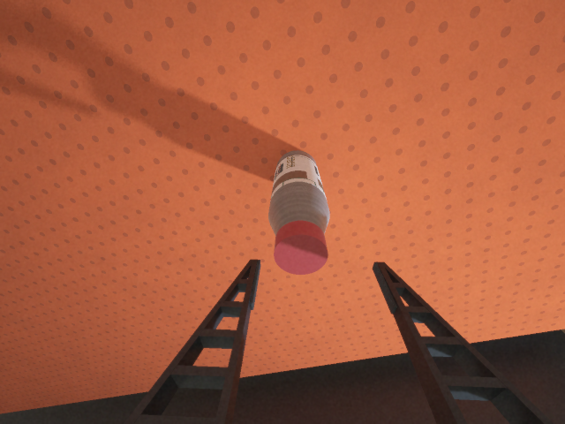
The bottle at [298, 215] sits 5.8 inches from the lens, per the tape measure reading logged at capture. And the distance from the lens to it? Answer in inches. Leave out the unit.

5.8

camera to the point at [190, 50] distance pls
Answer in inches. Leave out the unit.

8

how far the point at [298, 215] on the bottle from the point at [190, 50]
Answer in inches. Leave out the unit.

7.5

